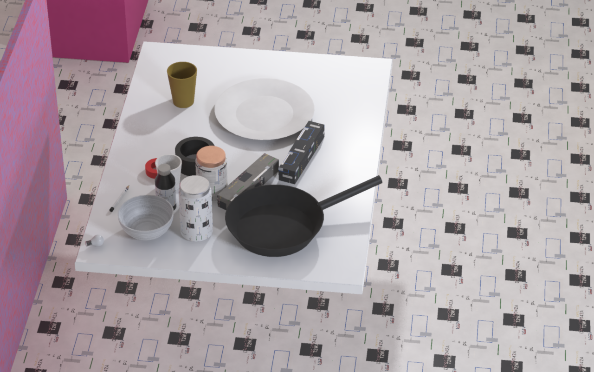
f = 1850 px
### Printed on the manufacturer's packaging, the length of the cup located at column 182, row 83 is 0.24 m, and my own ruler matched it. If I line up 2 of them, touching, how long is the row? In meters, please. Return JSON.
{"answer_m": 0.48}

